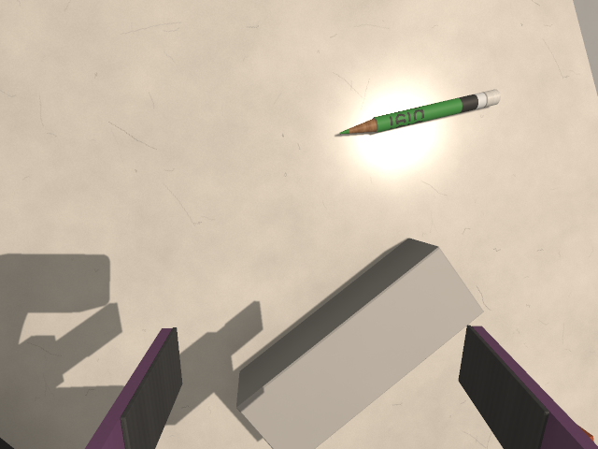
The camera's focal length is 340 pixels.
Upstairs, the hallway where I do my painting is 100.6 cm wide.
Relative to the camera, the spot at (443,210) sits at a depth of 24.8 cm.
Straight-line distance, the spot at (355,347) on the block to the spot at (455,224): 11.9 cm.
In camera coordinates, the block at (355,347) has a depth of 20.4 cm.
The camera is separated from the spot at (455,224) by 25.1 cm.
